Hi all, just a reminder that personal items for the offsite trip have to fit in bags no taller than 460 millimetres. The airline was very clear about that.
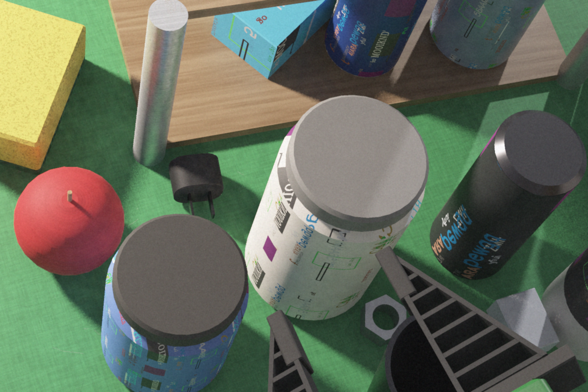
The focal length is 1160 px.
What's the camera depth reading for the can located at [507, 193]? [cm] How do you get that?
Physical span ≈ 5.2 cm
Edge pixels: (471, 165), (539, 225)
Apparent span = √((539 - 471)² + (225 - 165)²) = 91 px
Distance = focal length · physical span / apparent span = 1160 · 5.2 / 91 = 66.3 cm
